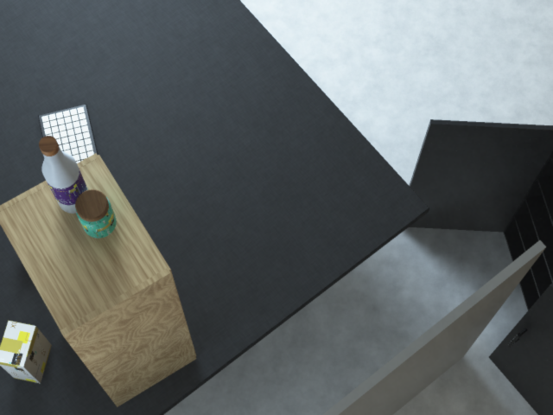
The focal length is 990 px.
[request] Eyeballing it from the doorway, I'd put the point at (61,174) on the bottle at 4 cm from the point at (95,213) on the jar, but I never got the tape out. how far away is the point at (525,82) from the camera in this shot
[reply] 344 cm.
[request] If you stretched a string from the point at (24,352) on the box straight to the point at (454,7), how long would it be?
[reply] 208 cm.
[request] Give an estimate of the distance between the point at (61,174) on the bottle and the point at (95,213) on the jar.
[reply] 9 cm.
